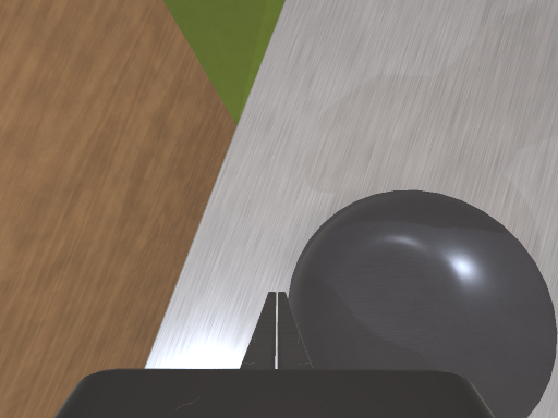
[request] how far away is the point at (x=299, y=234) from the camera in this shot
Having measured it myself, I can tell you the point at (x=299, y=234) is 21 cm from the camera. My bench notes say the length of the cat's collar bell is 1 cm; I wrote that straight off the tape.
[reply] 21 cm
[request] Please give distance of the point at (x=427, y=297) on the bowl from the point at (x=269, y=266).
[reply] 14 cm
